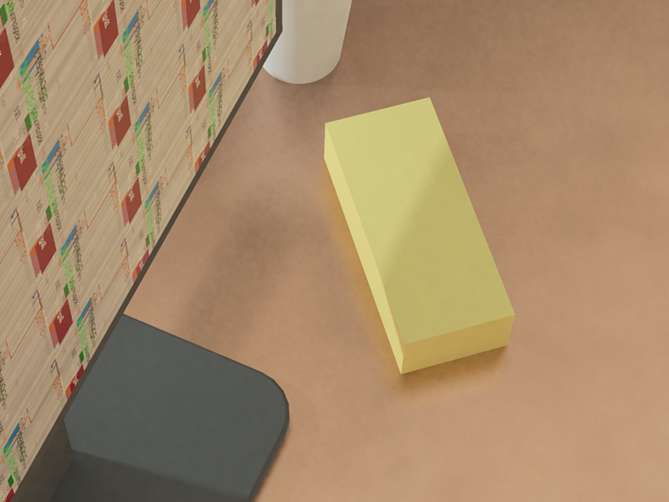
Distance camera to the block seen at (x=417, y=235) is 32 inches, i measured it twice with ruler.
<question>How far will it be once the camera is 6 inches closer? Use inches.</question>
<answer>26 inches</answer>
